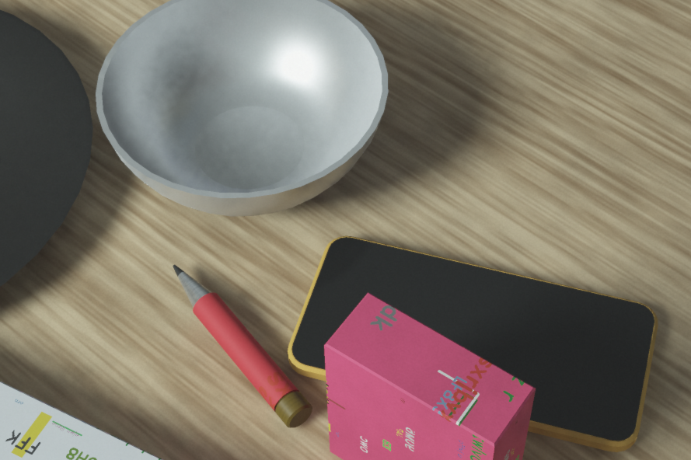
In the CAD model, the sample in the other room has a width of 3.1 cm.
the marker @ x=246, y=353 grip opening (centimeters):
1.4
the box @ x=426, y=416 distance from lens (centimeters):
50.6
